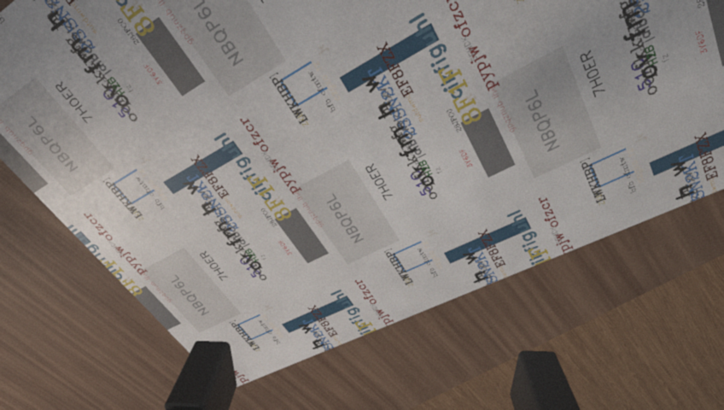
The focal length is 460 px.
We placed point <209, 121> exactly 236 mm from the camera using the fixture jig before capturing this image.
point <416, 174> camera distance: 243 mm.
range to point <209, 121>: 236 mm.
